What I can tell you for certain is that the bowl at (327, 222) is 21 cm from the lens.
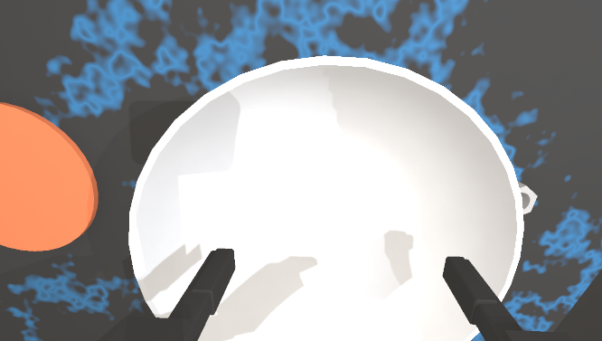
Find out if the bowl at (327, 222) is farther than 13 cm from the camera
Yes.
